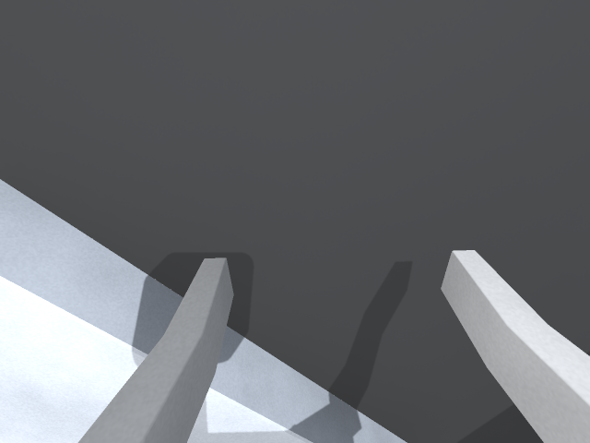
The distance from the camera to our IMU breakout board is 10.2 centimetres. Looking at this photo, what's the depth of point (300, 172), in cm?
approximately 8.9 centimetres
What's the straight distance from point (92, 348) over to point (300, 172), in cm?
approximately 7.9 centimetres
